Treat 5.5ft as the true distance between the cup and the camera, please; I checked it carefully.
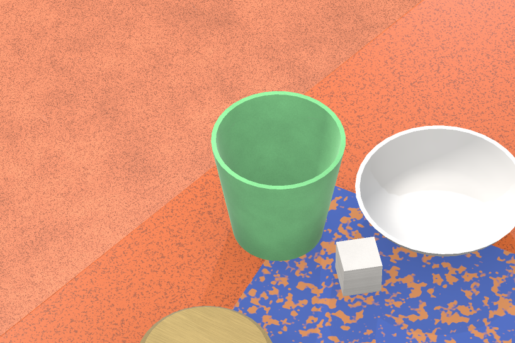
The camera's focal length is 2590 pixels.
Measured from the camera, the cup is 5.5ft away.
